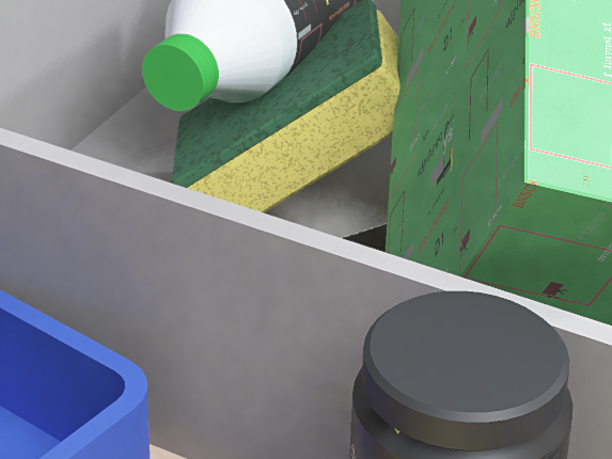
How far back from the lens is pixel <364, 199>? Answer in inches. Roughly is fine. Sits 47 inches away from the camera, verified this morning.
47 inches

